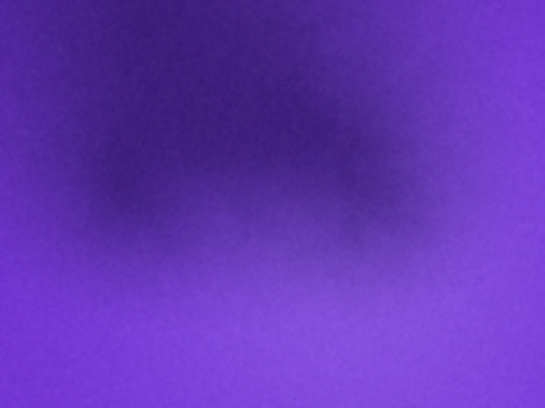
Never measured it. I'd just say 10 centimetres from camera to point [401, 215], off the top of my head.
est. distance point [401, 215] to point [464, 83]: 5.1 centimetres
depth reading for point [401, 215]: 26.3 centimetres
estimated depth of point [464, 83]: 25.4 centimetres
